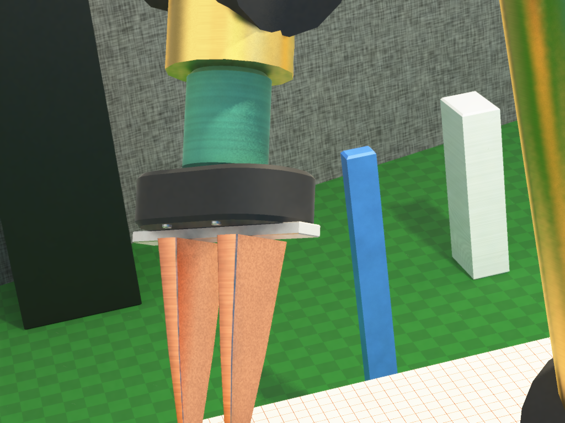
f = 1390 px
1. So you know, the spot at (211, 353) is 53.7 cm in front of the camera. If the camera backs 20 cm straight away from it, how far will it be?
73.7 cm.
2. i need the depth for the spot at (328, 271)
235.9 cm.
